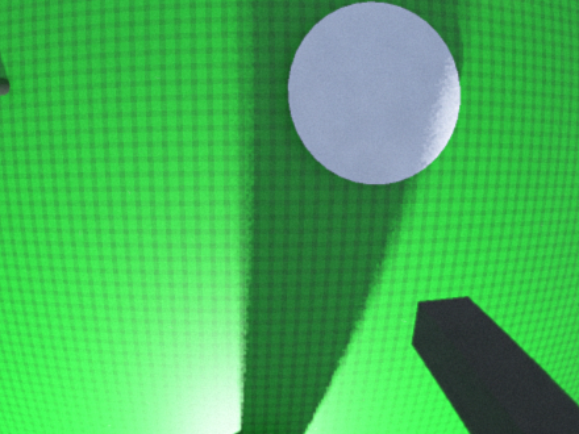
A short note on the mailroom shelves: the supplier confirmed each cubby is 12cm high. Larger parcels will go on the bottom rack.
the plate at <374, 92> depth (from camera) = 34.1cm.
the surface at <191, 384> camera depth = 40cm.
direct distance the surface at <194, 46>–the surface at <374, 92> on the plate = 14.5cm.
